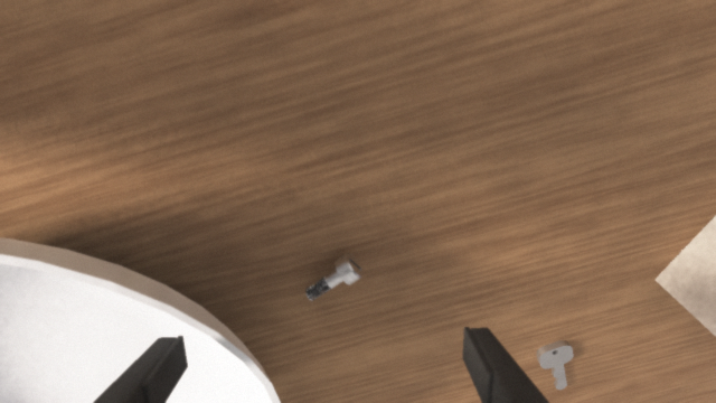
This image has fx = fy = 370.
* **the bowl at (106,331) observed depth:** 154 mm
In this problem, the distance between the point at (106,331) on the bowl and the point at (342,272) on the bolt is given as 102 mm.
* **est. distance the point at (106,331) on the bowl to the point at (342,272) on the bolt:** 102 mm
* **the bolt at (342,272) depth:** 144 mm
